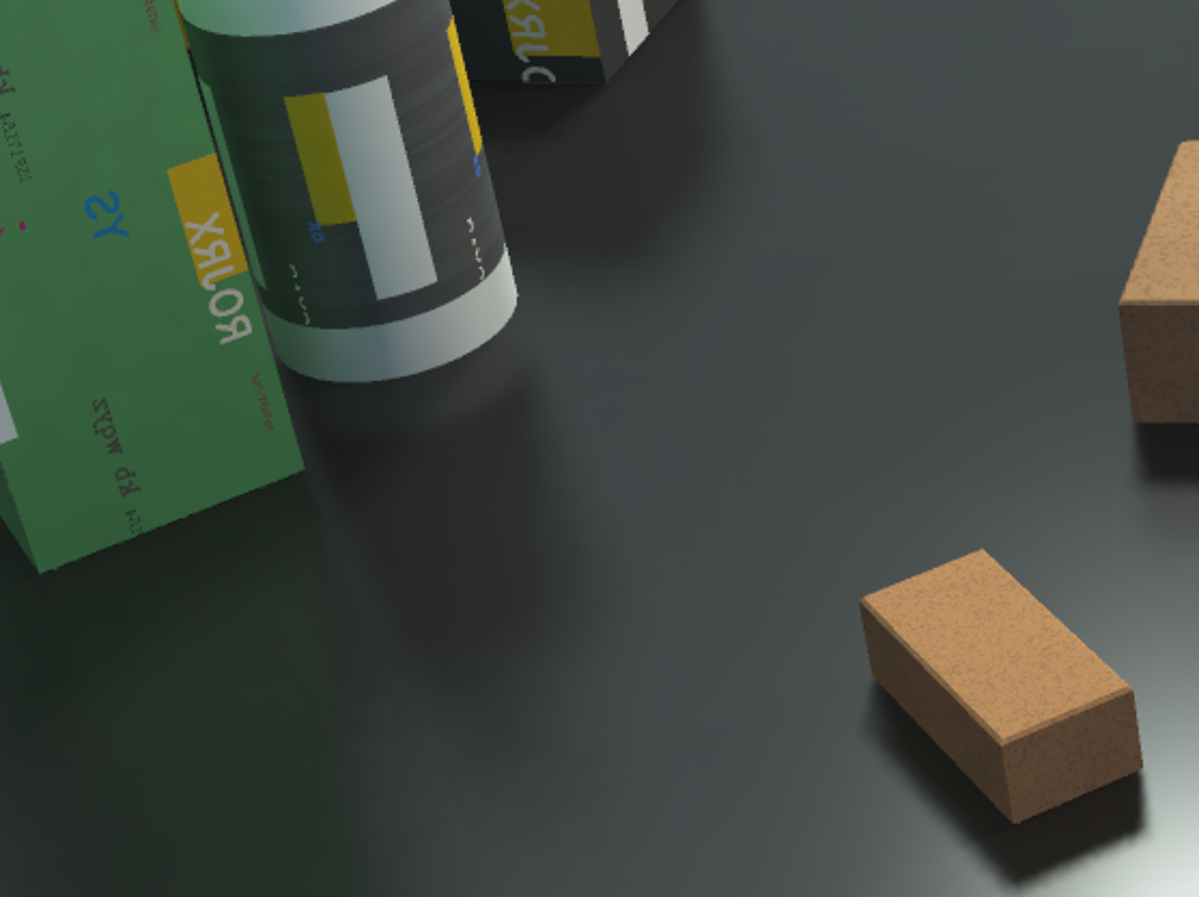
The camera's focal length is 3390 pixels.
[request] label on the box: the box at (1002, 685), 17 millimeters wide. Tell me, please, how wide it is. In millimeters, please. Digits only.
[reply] 17
